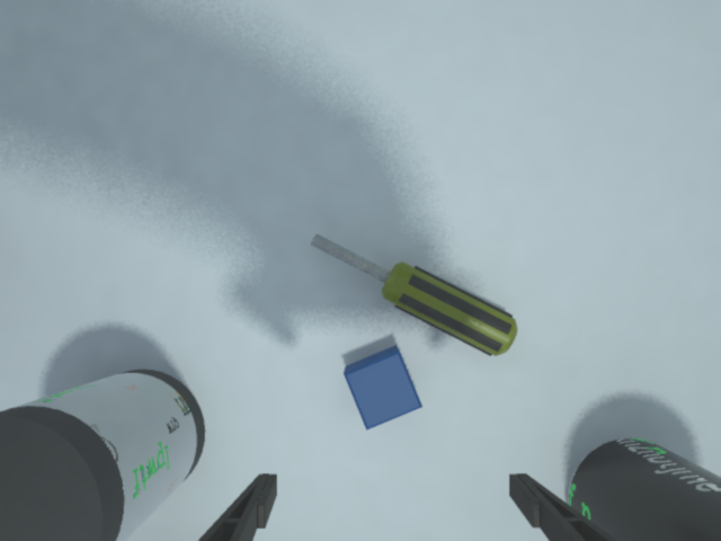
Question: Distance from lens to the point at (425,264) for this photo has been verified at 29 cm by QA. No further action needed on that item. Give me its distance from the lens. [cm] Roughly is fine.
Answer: 29 cm

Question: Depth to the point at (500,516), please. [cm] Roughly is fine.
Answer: roughly 28 cm

